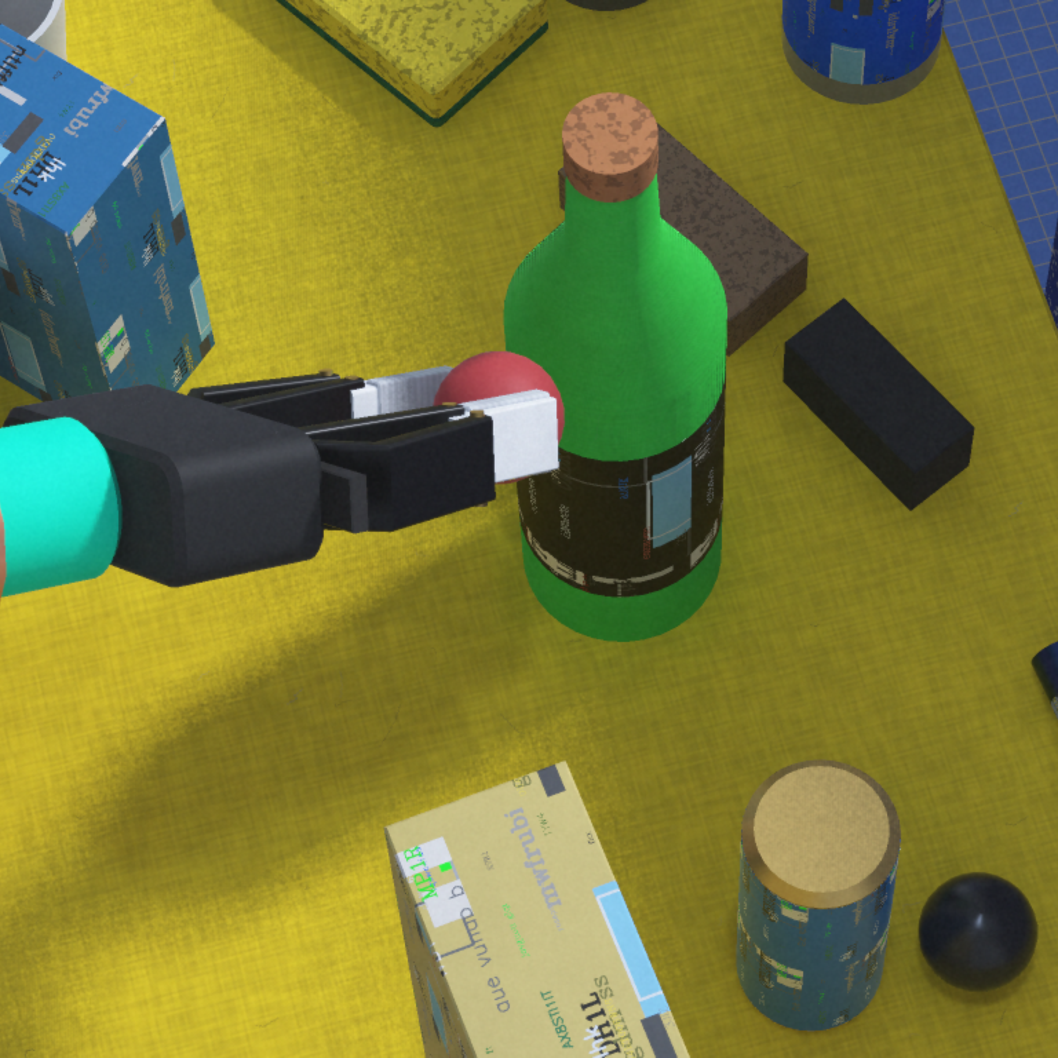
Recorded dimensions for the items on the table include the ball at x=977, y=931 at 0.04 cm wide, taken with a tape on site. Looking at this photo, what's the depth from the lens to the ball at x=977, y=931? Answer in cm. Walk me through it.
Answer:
0.04 cm can't be right, so I'll go by the picture.
Real size ~ 4.2 cm
Opposite edges: (918, 931), (1036, 931)
Apparent size = 1036 - 918 = 118 px
Focal length ~ 3900 px
Distance from the camera = focal length * real size / apparent size = 3900 * 4.2 / 118 = 138.8 cm
